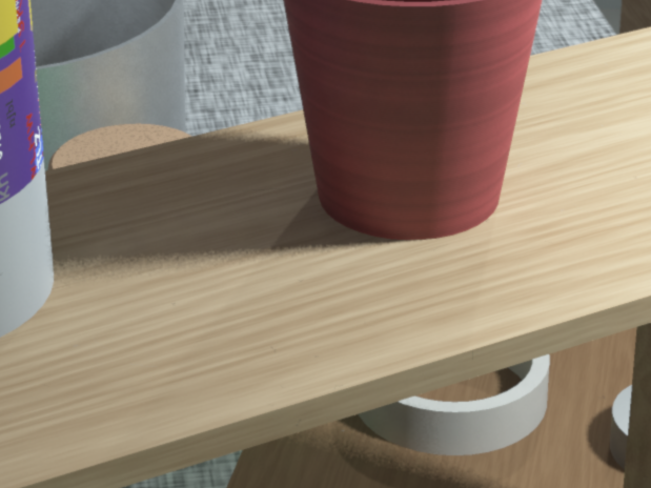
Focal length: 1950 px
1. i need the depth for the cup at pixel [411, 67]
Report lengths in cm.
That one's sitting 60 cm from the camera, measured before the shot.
60 cm
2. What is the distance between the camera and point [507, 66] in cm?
61.5 cm
